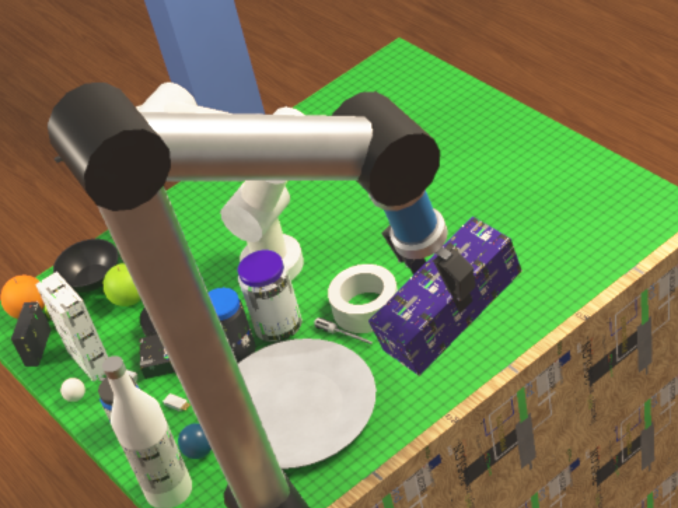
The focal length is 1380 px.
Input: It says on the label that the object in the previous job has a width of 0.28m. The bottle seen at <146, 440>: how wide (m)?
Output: 0.07m
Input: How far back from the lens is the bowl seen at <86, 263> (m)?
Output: 2.56m
